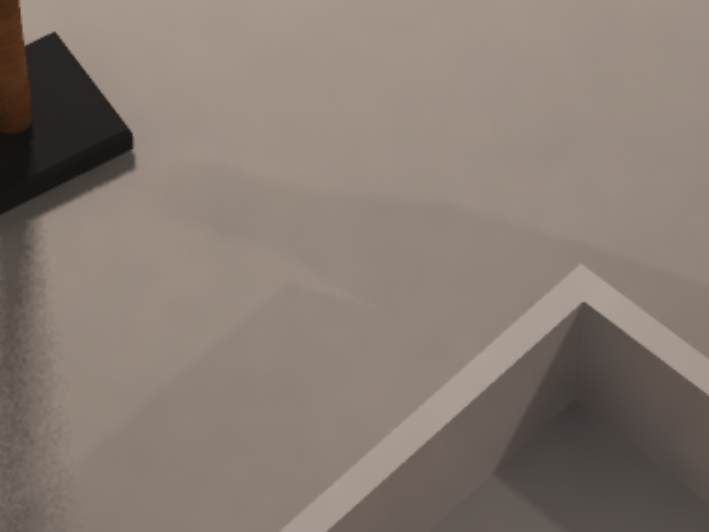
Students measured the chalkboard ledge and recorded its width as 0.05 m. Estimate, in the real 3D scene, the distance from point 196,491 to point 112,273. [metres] Around 0.12 m
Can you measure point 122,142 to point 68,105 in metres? Around 0.03 m
